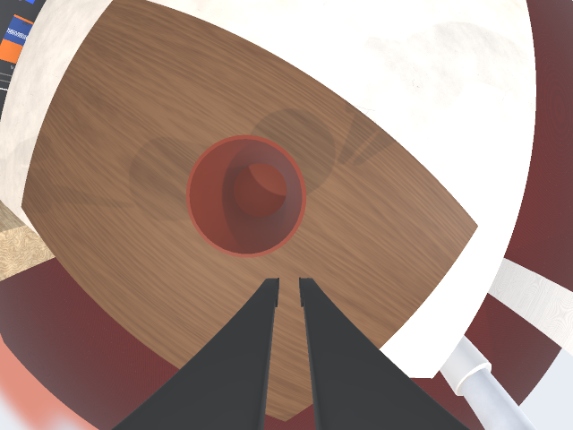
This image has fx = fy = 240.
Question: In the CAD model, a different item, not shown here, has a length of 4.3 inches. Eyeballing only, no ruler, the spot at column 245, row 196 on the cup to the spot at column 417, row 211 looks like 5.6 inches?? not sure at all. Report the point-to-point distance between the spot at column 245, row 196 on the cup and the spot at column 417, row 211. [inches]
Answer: 7.8 inches

